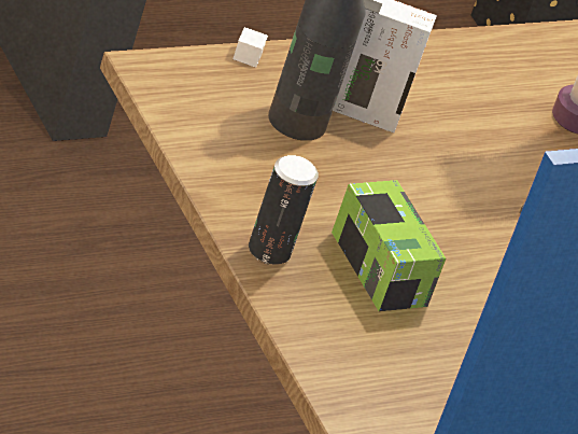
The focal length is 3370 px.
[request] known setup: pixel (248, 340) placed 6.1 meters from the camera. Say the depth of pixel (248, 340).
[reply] 6.1 meters
